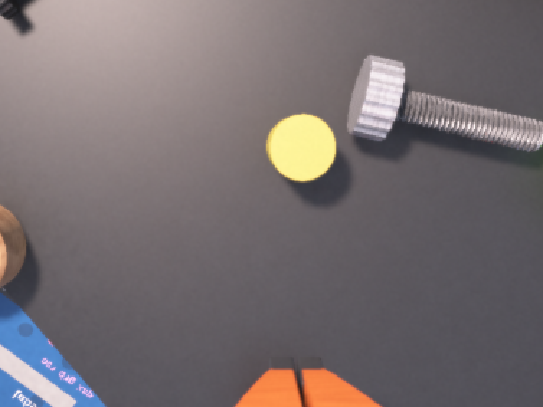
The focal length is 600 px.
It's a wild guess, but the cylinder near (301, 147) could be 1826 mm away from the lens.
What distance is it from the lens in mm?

207 mm

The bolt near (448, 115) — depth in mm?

216 mm

